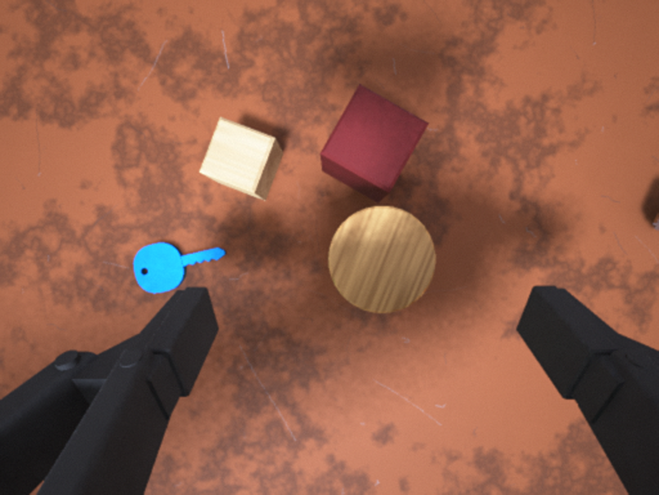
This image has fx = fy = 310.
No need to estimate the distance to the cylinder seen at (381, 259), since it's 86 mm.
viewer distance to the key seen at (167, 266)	129 mm
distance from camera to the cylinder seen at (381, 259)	86 mm
